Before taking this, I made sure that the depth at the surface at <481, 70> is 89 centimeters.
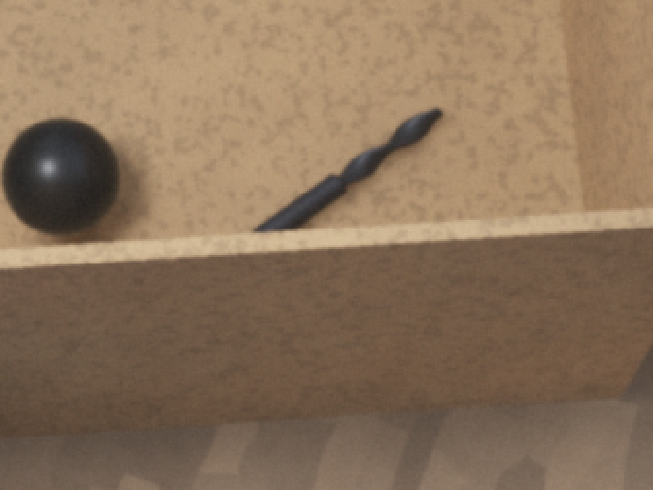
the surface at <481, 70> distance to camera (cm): 89
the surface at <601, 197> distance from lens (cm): 84.1
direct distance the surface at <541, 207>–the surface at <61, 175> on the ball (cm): 16.2
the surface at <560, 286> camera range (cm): 73.1
